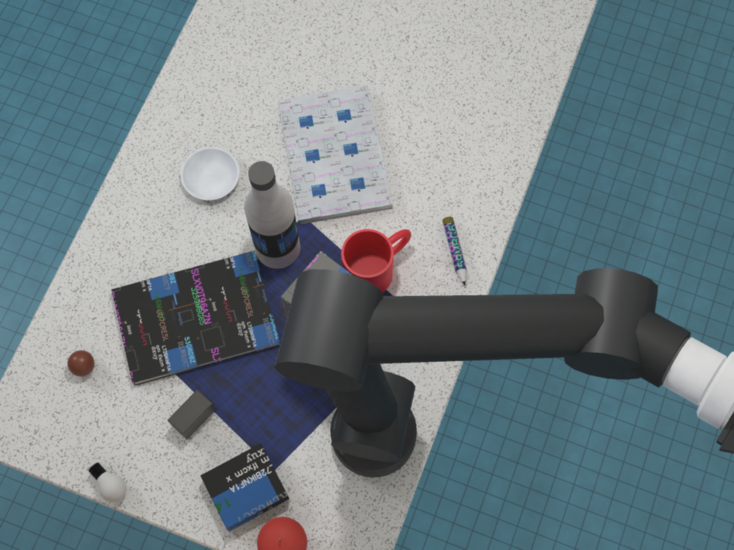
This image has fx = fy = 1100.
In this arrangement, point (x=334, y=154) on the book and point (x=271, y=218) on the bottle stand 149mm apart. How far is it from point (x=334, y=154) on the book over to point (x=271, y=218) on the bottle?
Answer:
149mm.
